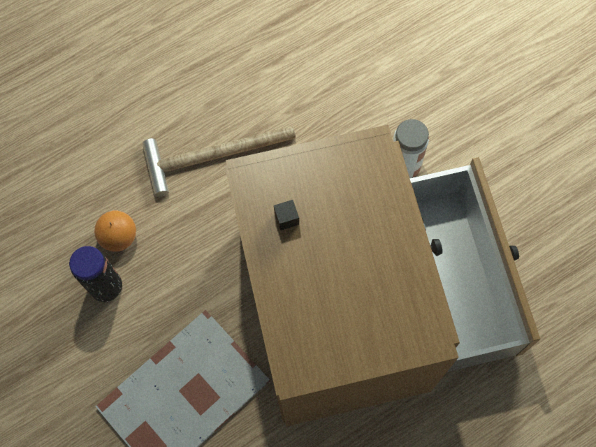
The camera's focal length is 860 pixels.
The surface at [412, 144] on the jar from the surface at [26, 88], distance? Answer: Somewhere around 0.77m.
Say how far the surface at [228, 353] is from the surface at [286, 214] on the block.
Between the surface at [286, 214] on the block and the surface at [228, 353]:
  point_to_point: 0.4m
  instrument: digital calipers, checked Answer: Straight line: 0.4m.
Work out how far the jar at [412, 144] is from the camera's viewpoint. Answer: Depth: 1.64m.
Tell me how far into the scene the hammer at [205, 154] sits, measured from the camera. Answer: The depth is 1.77m.
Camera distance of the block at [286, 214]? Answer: That's 1.37m.
